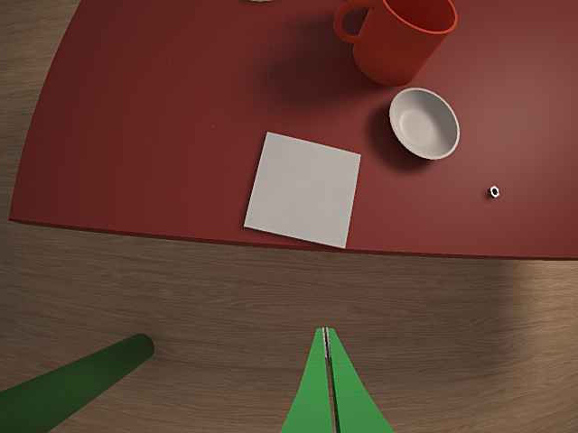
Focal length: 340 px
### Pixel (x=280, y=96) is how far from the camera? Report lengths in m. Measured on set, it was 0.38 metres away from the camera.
0.38 meters

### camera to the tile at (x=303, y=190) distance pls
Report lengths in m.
0.357 meters

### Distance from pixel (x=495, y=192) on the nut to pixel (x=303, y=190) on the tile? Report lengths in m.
0.252 meters

